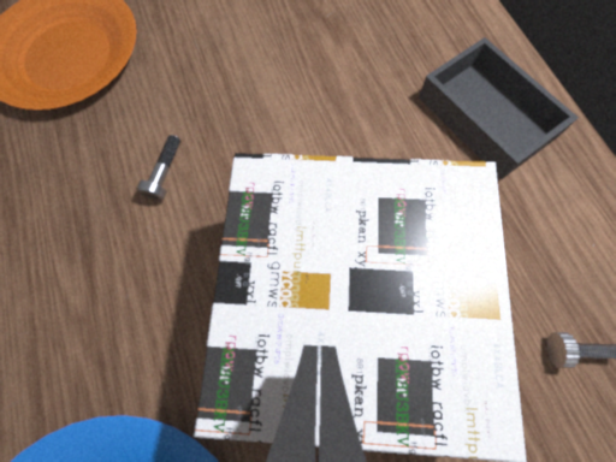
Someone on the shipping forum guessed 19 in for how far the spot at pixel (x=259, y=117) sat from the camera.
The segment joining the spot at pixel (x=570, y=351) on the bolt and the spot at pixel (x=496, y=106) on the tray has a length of 8 in.
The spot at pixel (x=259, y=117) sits 14 in from the camera.
